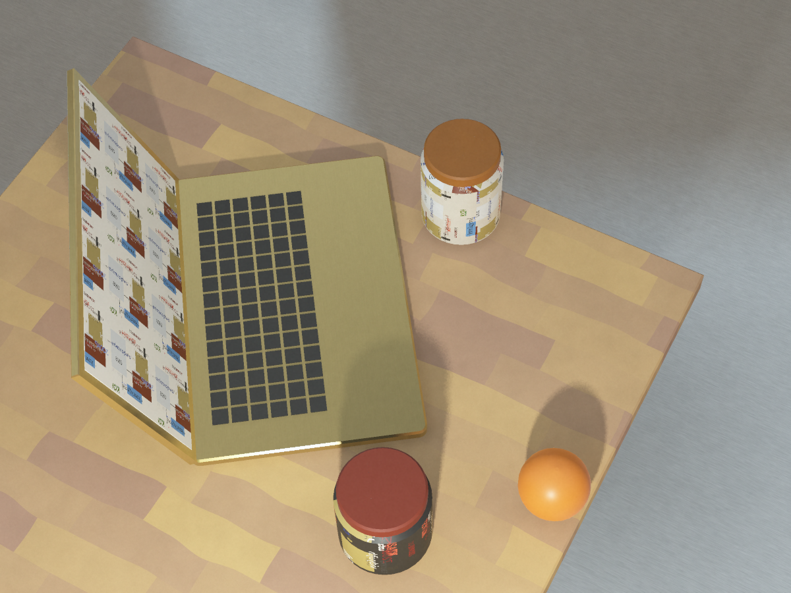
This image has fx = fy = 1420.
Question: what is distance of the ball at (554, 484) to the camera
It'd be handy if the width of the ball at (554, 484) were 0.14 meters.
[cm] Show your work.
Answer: True span ≈ 6.5 cm
Edge pixels: (518, 484), (590, 484)
Span in pixels = 590 − 518 = 72 px
Distance from the camera = focal length × true span / span in pixels = 1420 × 6.5 / 72 = 128.2 cm
